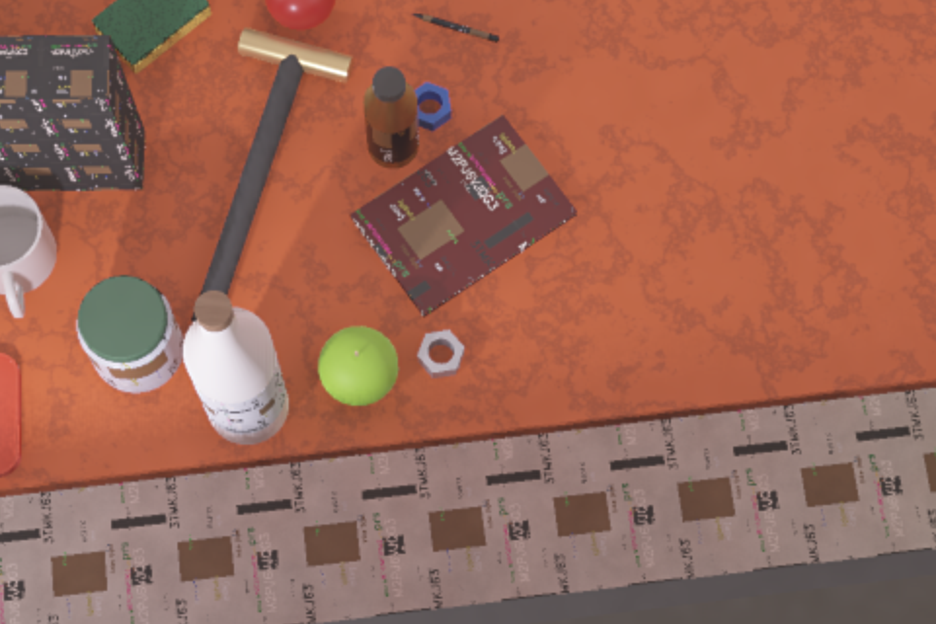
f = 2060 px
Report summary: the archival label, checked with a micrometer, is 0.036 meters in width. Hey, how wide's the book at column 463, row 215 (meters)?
0.12 meters
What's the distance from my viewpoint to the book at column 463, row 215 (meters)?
1.97 meters
